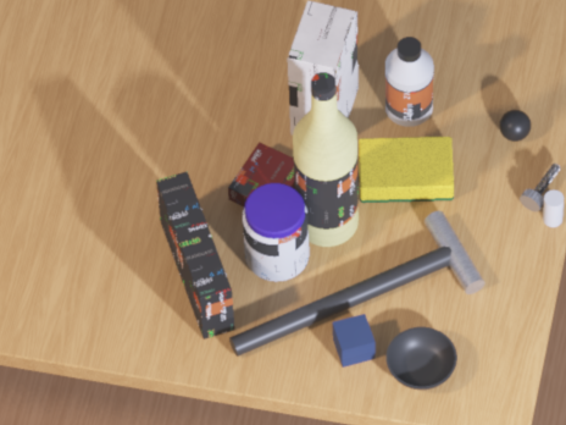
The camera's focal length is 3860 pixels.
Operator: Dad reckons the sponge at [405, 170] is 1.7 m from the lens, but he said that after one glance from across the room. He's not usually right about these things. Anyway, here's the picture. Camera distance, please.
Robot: Somewhere near 4.71 m.
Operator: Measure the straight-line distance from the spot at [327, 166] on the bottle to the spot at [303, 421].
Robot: ~1.02 m
